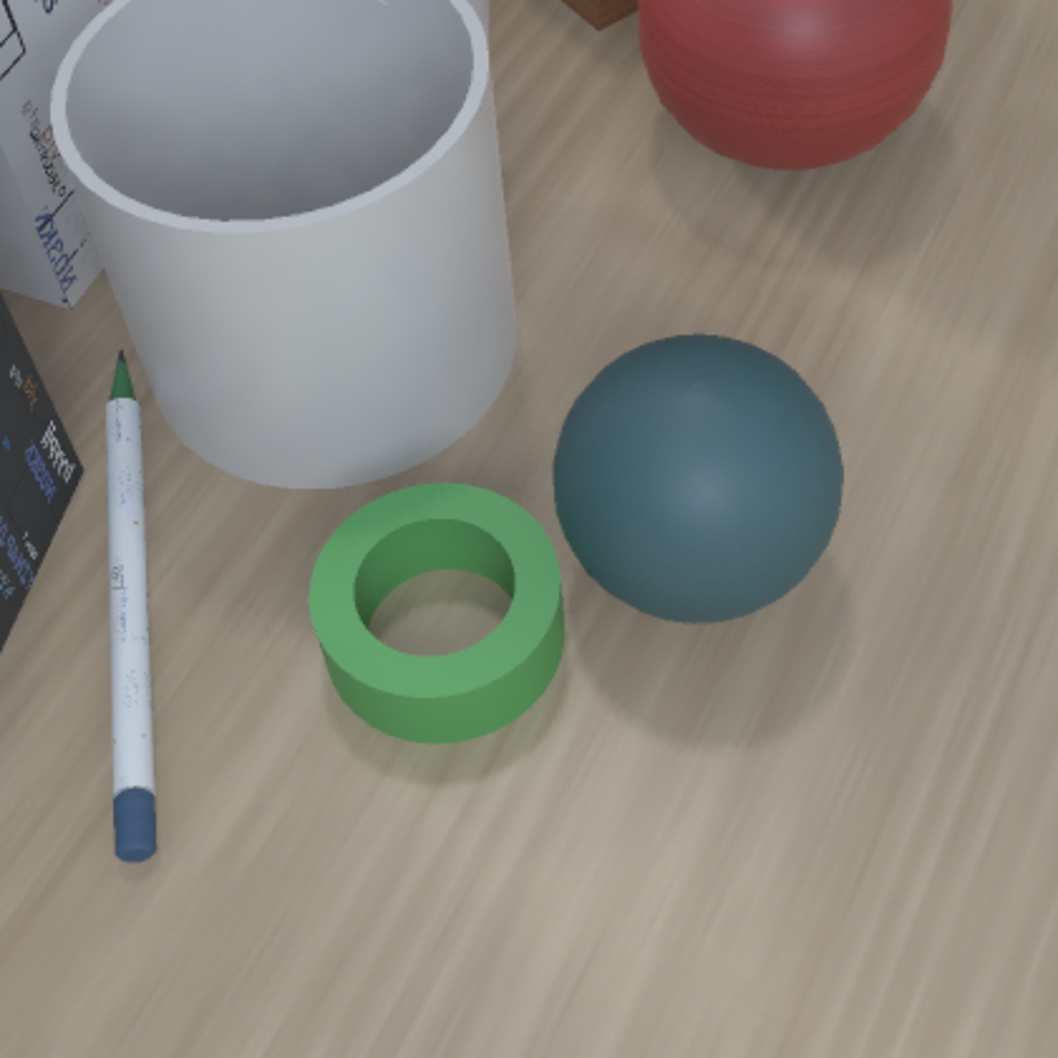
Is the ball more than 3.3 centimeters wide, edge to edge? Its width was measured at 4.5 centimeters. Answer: yep
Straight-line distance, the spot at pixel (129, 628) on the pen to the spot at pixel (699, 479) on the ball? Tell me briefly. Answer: I get 10.3 centimeters.
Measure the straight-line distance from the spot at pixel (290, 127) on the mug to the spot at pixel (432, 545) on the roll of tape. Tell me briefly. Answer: 9.4 centimeters
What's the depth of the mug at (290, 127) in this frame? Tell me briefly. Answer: The camera is 32.6 centimeters from the mug at (290, 127).
